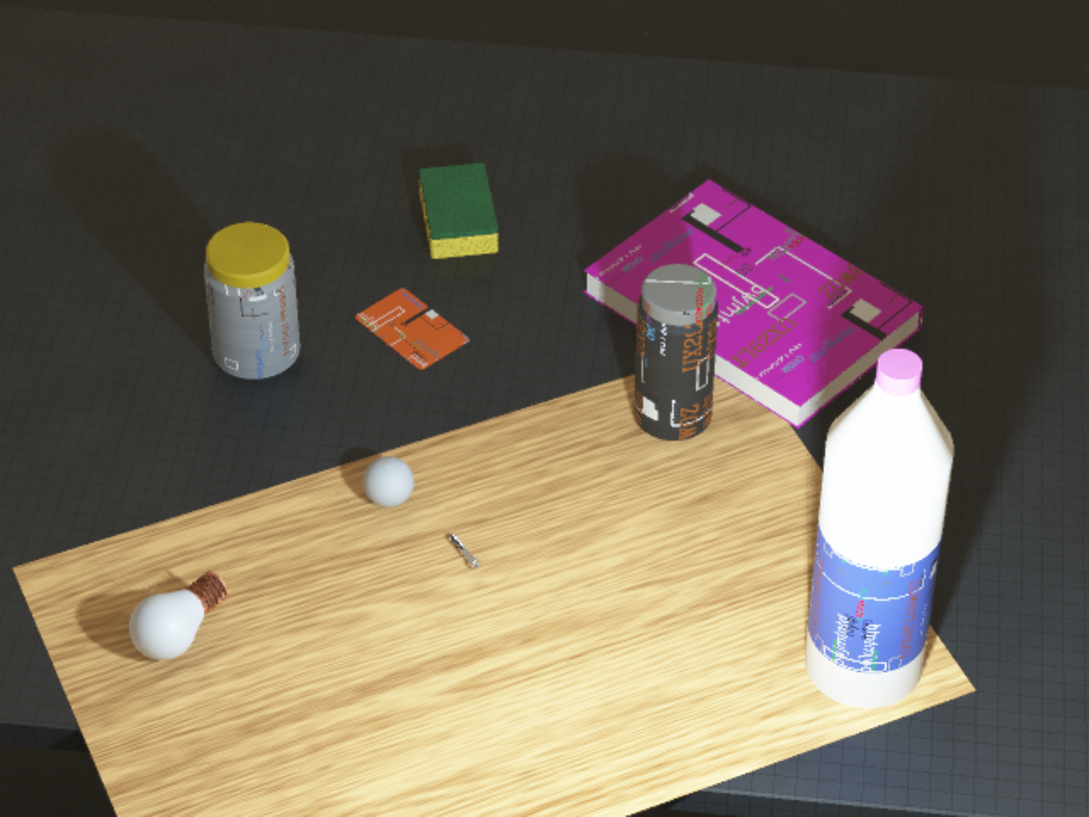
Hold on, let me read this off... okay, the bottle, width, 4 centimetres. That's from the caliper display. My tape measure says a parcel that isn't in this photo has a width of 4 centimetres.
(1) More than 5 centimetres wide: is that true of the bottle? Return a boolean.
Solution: false
